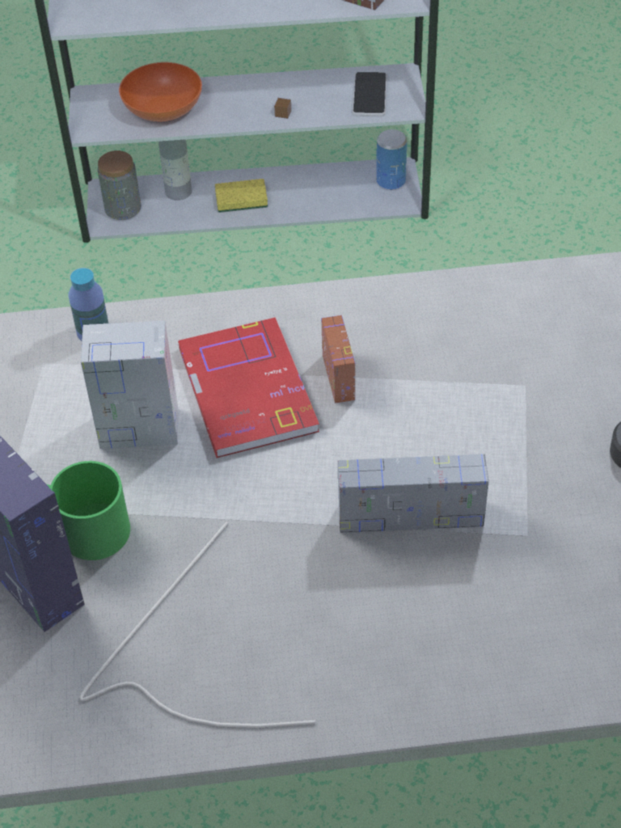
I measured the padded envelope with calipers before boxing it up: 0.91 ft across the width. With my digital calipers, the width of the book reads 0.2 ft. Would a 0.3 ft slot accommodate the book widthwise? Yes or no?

yes

